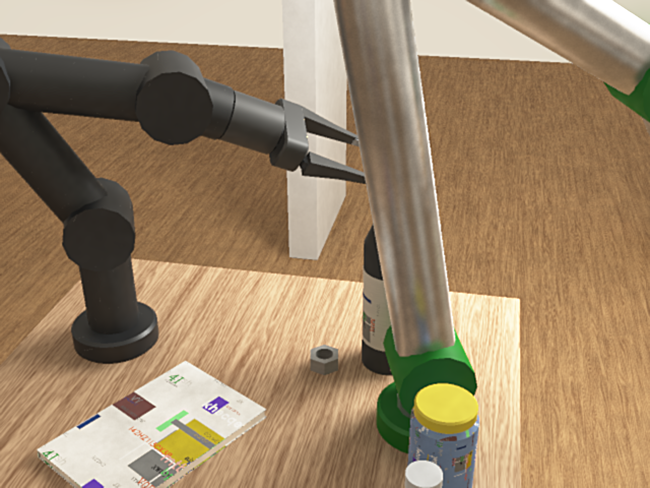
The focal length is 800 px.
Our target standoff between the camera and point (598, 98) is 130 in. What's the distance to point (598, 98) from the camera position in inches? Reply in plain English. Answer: Roughly 172.3 in.
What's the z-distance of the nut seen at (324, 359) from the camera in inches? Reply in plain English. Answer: I'd estimate 43.1 in.
